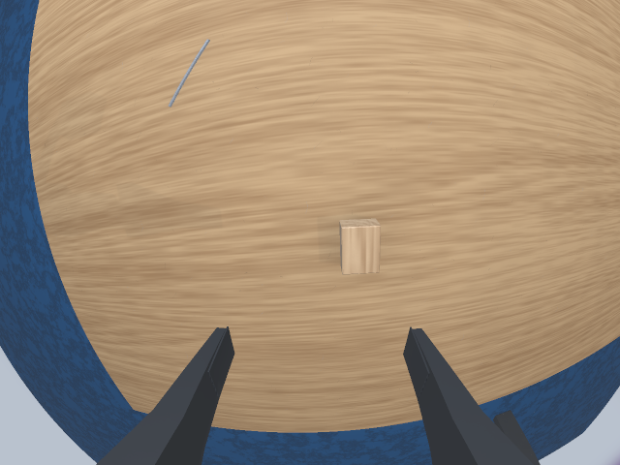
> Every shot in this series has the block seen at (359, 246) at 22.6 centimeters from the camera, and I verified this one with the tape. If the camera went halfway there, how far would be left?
It works out to 11.3 centimeters.
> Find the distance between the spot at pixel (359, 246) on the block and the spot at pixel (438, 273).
10.2 centimeters
